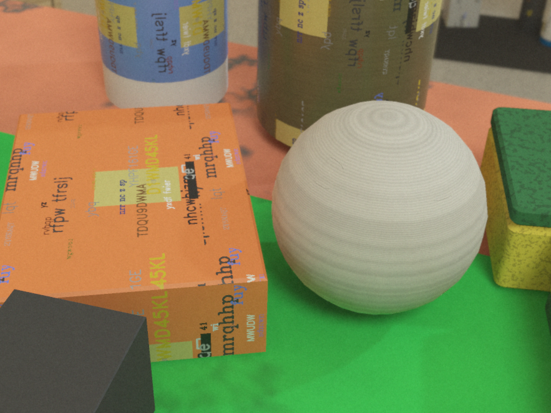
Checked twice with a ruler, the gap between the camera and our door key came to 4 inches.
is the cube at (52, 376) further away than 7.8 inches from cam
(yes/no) no
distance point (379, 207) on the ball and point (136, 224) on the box I get 2.6 inches.
